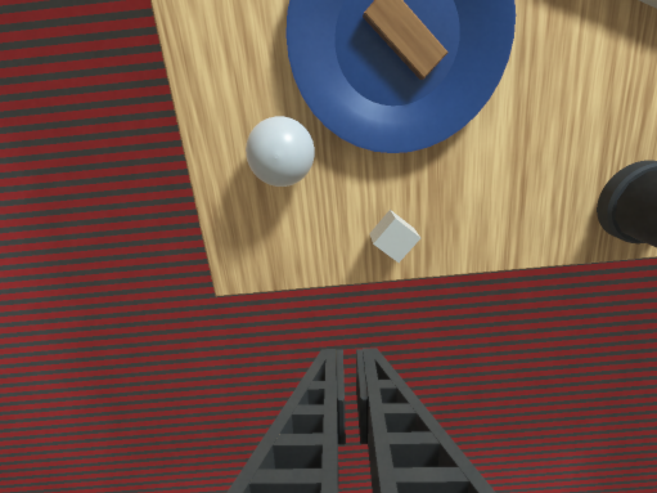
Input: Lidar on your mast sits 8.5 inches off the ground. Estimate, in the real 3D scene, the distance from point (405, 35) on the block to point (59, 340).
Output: 53.5 inches
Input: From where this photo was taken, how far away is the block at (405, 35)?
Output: 13.8 inches
